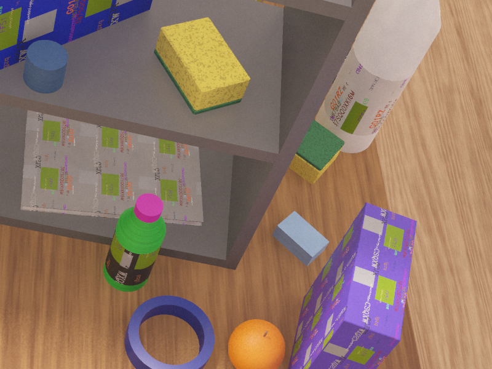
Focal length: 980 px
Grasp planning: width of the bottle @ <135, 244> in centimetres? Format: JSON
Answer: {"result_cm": 5}
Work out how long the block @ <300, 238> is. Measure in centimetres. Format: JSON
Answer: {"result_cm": 6}
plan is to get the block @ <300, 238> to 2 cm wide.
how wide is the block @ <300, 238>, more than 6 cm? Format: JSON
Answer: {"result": false}
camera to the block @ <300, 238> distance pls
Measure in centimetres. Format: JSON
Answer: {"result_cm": 125}
